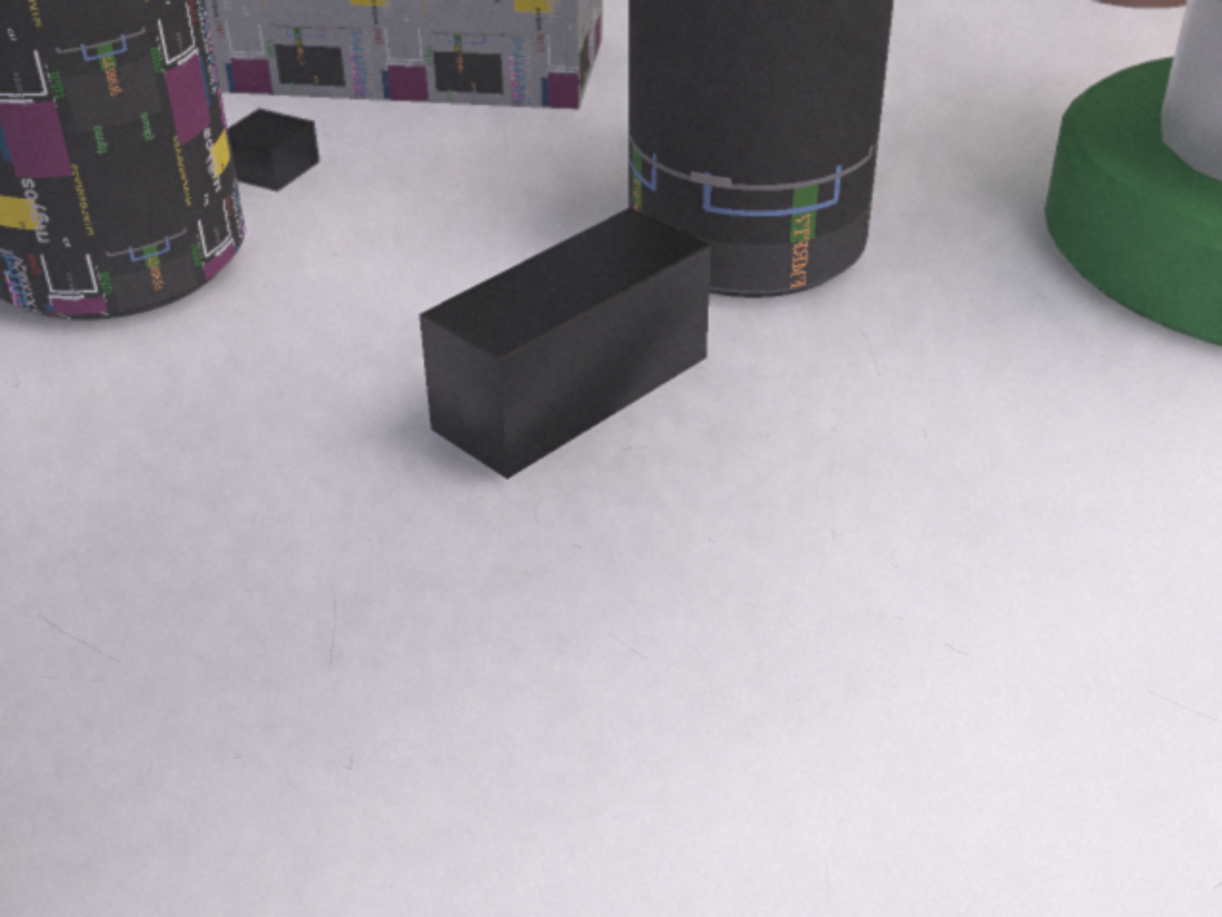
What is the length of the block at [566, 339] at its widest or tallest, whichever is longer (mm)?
83
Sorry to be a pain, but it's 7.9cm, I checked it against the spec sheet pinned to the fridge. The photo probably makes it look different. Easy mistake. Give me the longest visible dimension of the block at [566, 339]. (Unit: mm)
79
